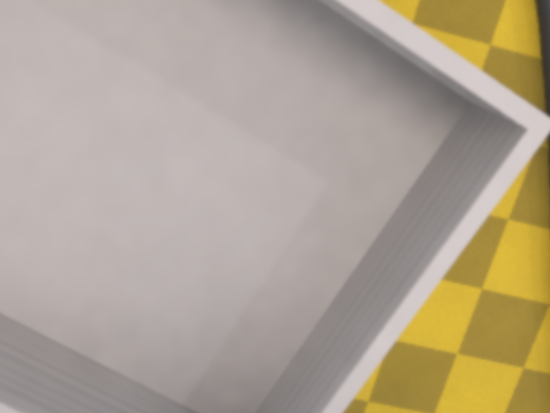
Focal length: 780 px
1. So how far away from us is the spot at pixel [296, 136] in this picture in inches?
7.3 in.
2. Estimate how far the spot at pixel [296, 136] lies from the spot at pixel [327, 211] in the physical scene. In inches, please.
0.8 in.
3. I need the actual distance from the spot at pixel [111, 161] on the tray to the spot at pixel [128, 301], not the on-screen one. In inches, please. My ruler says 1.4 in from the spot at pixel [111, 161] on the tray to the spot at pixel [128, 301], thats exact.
1.4 in.
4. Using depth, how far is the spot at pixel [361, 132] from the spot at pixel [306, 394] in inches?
2.5 in.
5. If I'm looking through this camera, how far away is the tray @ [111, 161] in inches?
7.3 in.
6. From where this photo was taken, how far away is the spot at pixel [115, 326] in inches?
7.7 in.
